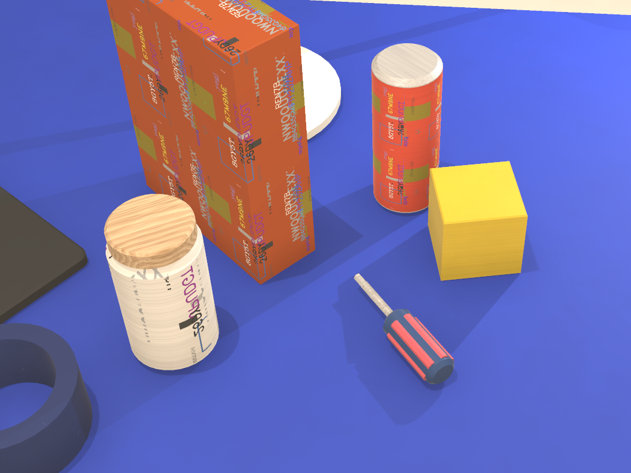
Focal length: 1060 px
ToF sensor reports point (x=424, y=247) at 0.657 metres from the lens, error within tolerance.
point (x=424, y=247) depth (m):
0.657
